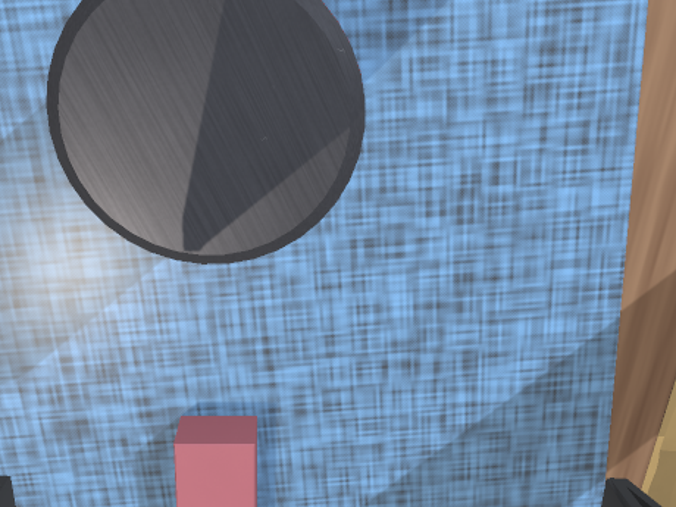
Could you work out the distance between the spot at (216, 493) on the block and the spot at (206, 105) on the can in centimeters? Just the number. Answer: 20.2
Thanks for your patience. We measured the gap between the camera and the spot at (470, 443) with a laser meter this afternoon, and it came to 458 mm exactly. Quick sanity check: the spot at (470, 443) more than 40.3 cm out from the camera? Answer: yes
